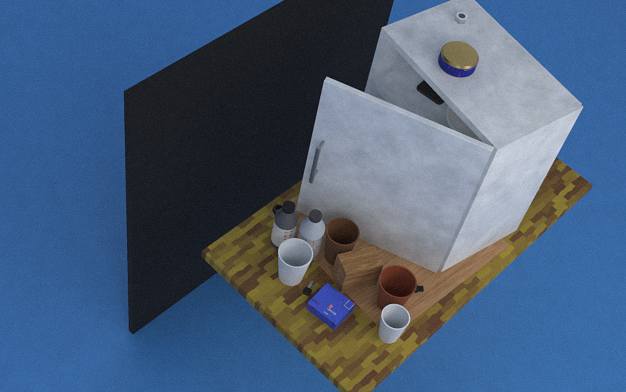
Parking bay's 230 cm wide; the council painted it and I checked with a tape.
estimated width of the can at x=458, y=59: 8 cm.
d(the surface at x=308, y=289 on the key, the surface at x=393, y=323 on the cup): 22 cm.
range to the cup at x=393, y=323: 222 cm.
